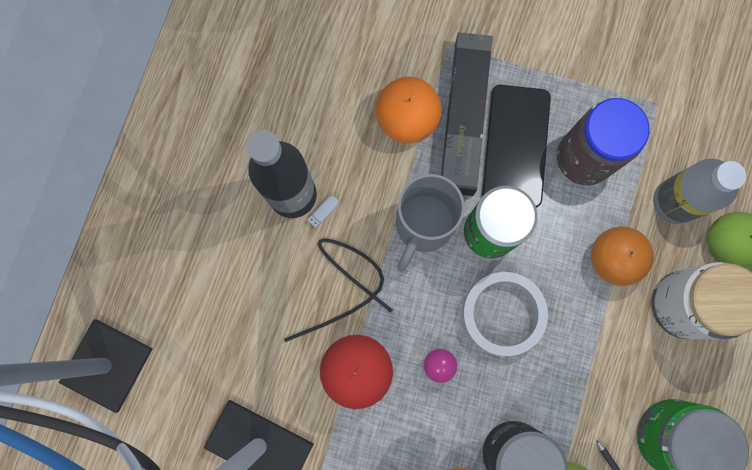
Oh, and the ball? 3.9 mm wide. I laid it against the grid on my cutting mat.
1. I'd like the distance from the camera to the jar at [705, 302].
~77.2cm
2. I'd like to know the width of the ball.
Roughly 3.9cm. The 3.9 mm figure must have the wrong number or unit.
